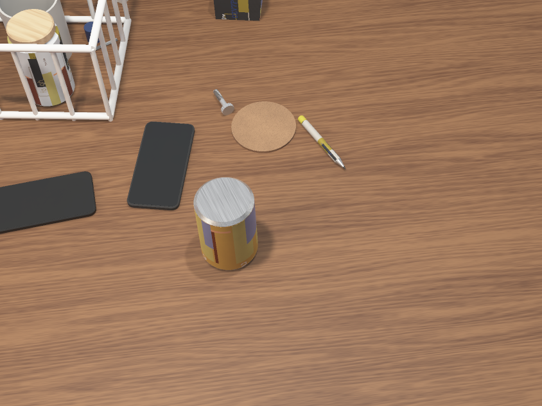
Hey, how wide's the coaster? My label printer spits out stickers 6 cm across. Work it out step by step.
Depth ≈ 132.5 cm
Edges: (231, 127), (295, 127)
Size in the image = 295 - 231 = 64 px
Focal length ≈ 920 px
Actual size = depth * size in the image / focal length = 132.5 * 64 / 920 = 9.2 cm
